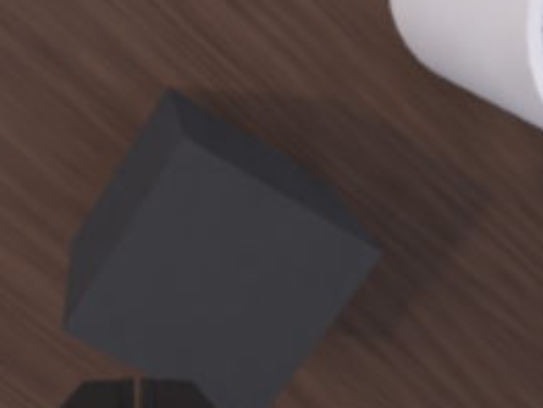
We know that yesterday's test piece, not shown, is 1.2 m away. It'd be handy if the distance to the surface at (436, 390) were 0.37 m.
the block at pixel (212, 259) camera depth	0.206 m
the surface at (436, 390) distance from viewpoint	0.3 m
